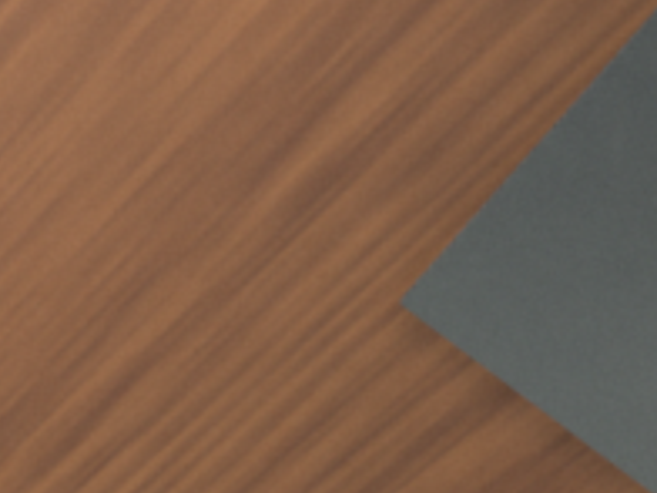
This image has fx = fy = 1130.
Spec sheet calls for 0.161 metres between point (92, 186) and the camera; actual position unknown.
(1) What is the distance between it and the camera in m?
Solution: 0.191
